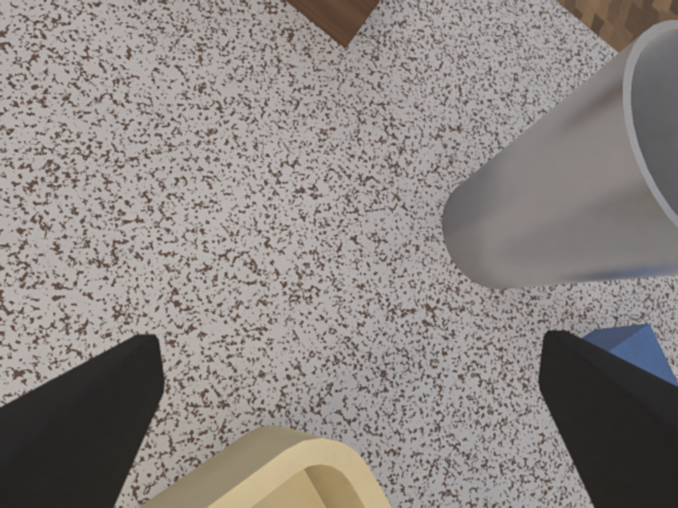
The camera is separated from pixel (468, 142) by 10 in.
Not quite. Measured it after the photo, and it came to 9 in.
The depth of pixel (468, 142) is 9 in.
